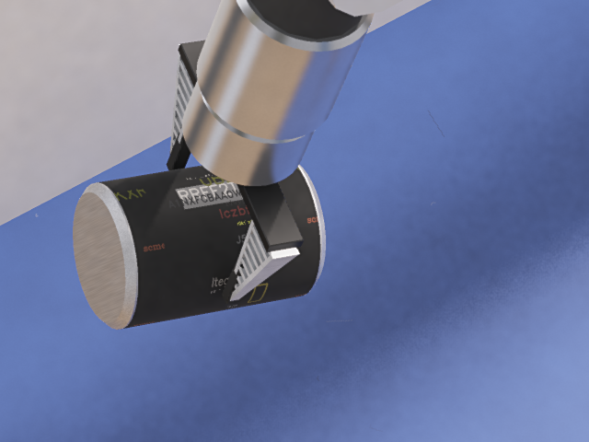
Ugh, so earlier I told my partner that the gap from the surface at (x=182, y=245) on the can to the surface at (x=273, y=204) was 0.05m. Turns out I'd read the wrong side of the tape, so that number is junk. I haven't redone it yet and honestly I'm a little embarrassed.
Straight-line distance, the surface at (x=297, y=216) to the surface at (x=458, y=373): 0.35m.
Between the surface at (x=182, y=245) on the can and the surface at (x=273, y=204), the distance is 0.06m.
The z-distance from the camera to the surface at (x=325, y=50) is 1.65m.
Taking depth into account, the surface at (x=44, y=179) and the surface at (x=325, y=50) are 0.56m apart.
